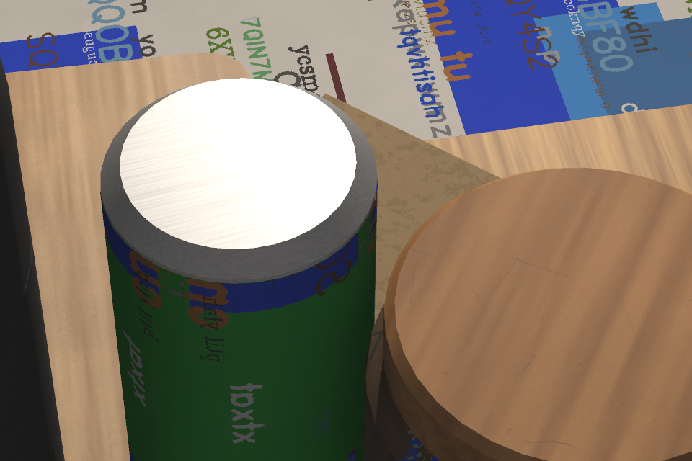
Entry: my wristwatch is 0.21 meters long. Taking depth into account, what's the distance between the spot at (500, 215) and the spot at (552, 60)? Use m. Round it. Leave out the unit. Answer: 1.38
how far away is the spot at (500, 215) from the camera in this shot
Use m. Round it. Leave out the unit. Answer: 0.45
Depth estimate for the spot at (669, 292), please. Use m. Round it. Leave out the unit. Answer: 0.44
